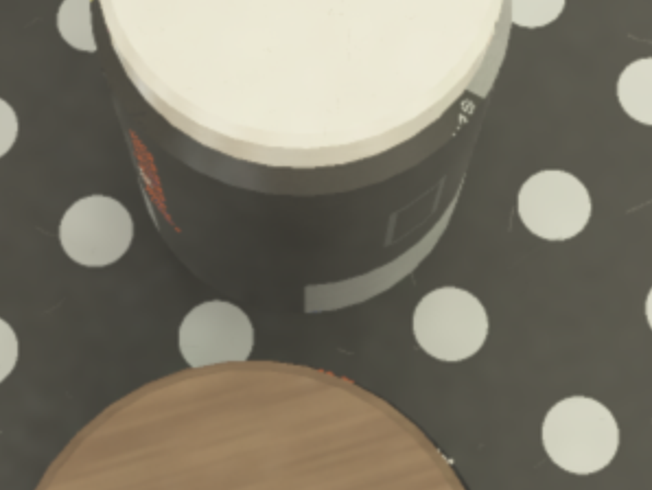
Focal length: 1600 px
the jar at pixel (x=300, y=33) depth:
27.7 centimetres
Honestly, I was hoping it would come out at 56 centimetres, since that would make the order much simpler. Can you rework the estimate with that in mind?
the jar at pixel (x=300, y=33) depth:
27.7 centimetres
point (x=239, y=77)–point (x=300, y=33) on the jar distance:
1.3 centimetres
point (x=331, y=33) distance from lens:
27.7 centimetres
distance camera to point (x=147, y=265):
39.5 centimetres
